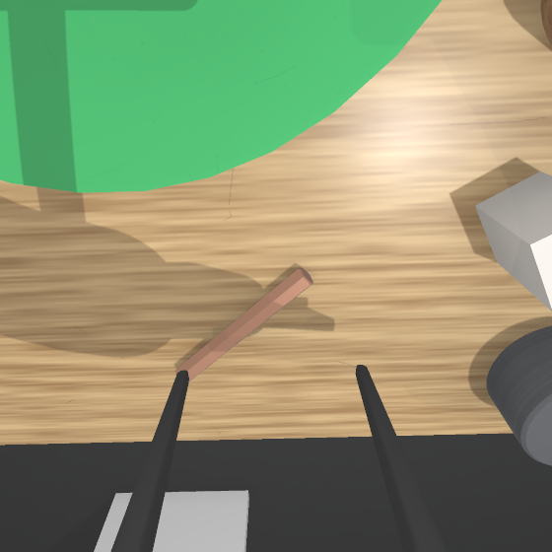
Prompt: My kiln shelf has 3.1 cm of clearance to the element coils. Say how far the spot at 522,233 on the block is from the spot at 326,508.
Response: The vector from the spot at 522,233 on the block to the spot at 326,508 has a length of 198.5 cm.

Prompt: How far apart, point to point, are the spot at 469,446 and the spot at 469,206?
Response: The distance from the spot at 469,446 to the spot at 469,206 is 173.1 cm.

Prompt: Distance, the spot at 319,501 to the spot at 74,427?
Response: Going straight from the spot at 319,501 to the spot at 74,427 covers 182.8 cm.

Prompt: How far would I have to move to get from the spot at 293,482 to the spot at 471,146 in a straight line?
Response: In the real scene, the spot at 293,482 and the spot at 471,146 are separated by 180.9 cm, point to point.

